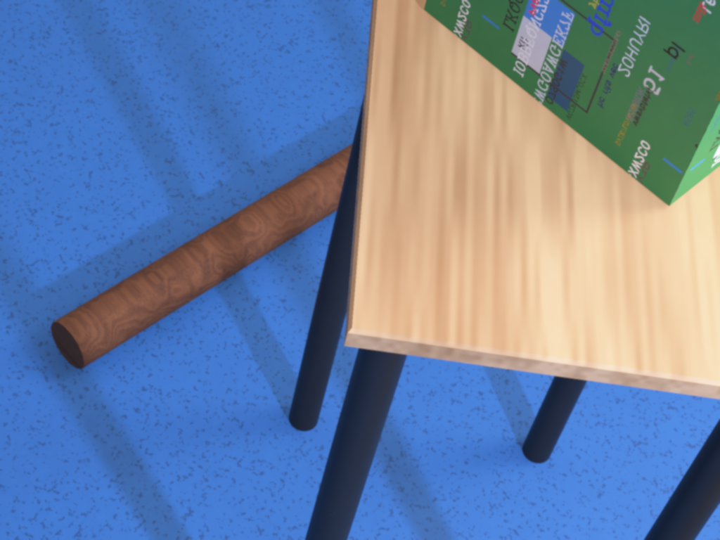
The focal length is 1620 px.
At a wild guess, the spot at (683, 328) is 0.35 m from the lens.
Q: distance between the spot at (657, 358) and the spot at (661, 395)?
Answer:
around 0.362 m
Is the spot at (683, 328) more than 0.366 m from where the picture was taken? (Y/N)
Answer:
Y
